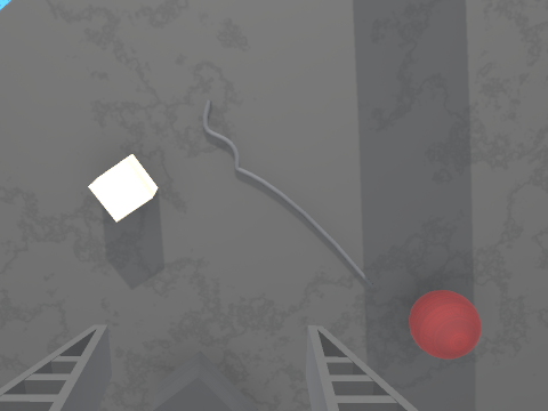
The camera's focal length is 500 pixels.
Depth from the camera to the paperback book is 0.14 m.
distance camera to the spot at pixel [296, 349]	0.45 m.
